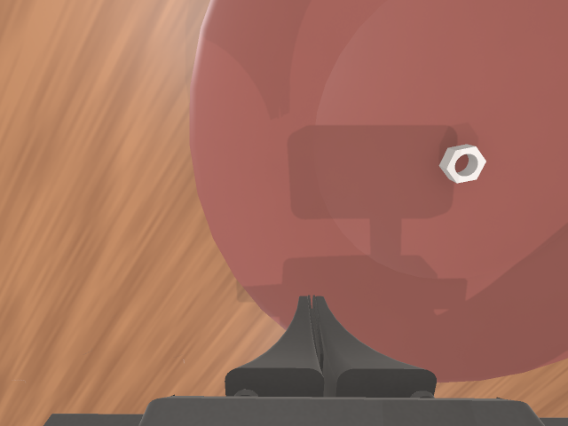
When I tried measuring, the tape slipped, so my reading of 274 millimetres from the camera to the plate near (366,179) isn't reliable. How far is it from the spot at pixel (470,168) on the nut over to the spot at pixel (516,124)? about 29 millimetres
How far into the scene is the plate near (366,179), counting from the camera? about 169 millimetres
